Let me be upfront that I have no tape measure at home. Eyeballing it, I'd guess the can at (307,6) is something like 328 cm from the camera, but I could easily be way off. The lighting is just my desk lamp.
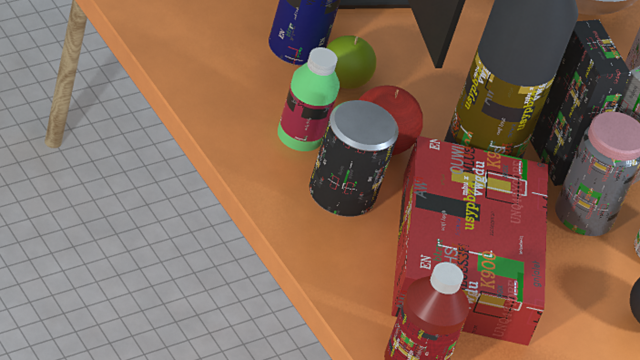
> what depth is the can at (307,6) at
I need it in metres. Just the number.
2.65
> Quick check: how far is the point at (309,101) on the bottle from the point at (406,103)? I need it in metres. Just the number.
0.11
